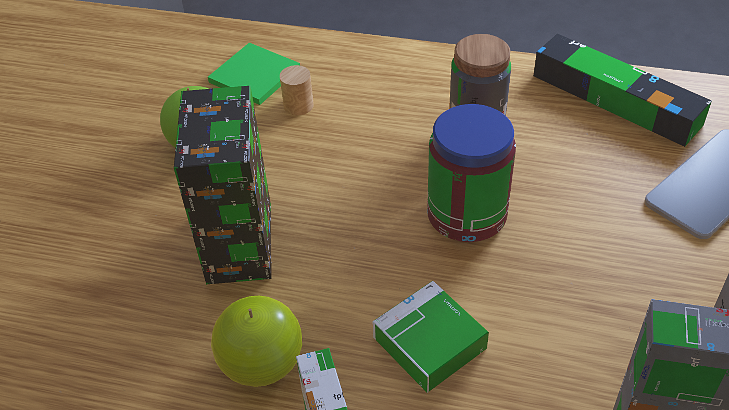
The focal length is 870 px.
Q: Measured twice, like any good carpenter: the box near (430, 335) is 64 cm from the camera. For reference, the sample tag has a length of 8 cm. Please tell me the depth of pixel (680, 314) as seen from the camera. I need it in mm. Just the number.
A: 498
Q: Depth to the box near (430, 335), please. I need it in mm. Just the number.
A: 640
